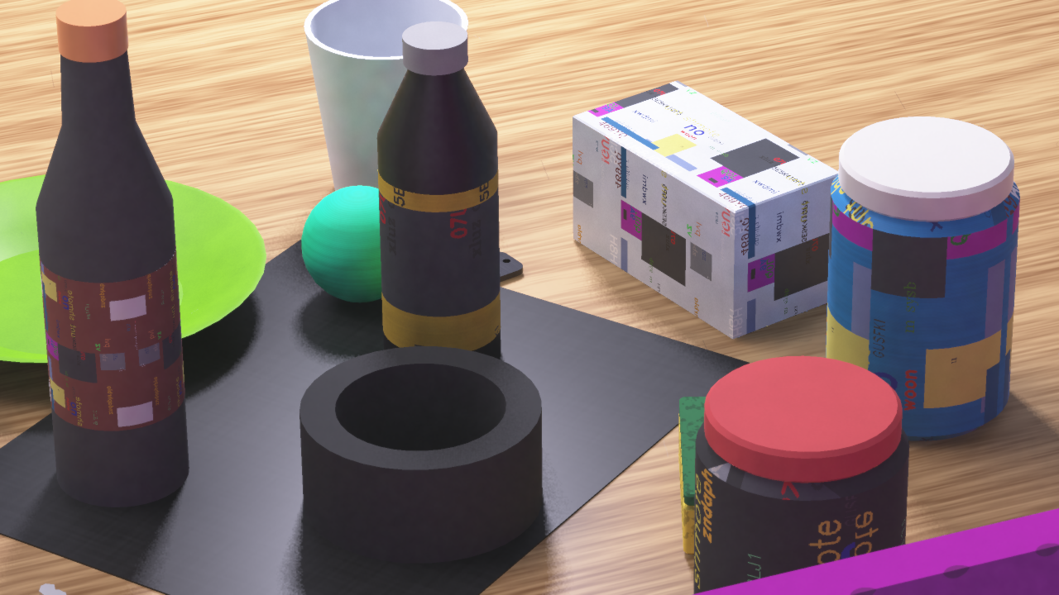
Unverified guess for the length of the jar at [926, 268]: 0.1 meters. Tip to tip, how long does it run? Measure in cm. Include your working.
Depth ≈ 184.7 cm
Edges: (917, 441), (927, 117)
Apparent size = √((927 - 917)² + (441 - 117)²) = 324 px
Focal length ≈ 4040 px
True size = depth · apparent size / focal length = 184.7 · 324 / 4040 = 14.8 cm
